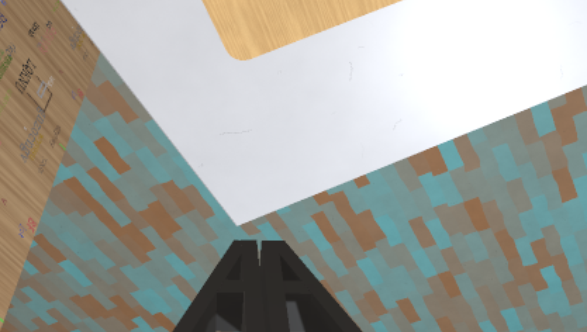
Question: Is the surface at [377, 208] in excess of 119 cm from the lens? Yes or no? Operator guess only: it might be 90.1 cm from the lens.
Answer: yes

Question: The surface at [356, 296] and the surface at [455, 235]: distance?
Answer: 34 cm

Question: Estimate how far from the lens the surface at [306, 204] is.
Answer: 164.1 cm

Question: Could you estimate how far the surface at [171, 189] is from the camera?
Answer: 157.7 cm

